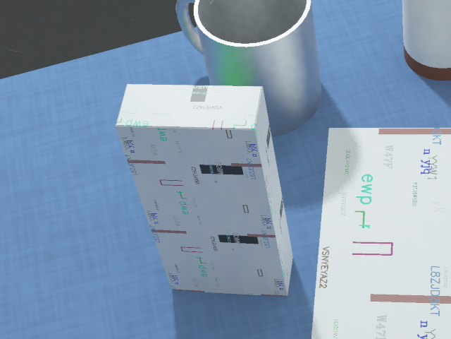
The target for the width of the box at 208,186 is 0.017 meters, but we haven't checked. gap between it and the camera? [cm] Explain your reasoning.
True size ≈ 9.1 cm
Opposite edges: (141, 202), (278, 177)
Size in pixels = sqrt((278 - 141)^2 + (202 - 177)^2) = 139 px
Focal length ≈ 1130 px
Depth = focal length * true size / size in pixels = 1130 * 9.1 / 139 = 74.0 cm
